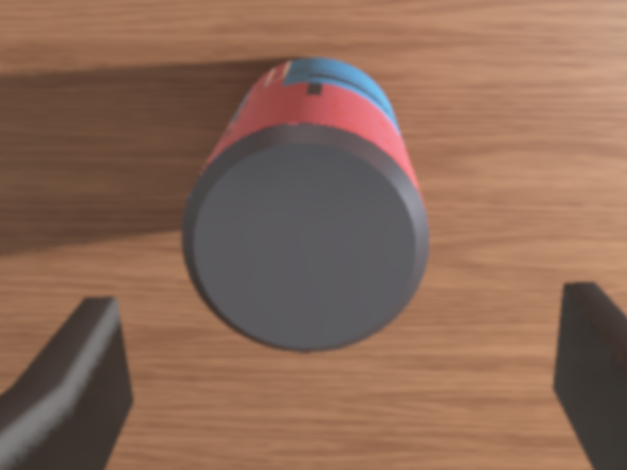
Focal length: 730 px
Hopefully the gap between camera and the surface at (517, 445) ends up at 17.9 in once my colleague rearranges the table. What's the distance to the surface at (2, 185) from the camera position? I'd say 12.4 in.
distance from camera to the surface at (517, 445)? Looks like 14.1 in.
